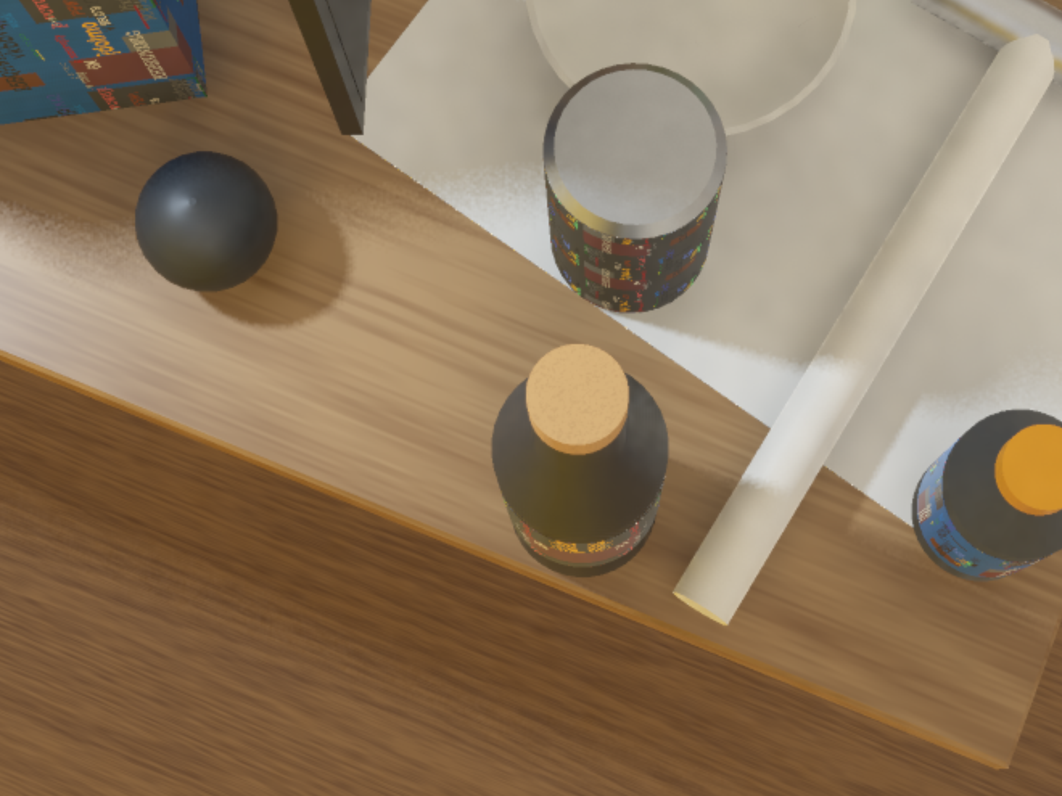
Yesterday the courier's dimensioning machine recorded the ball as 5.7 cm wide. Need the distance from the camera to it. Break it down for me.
Actual size ≈ 5.7 cm (your figure)
Edges: (135, 221), (277, 221)
Size in the image = 277 − 135 = 142 px
Focal length ≈ 1960 px
Distance from the camera = focal length × actual size / size in the image = 1960 × 5.7 / 142 = 78.7 cm
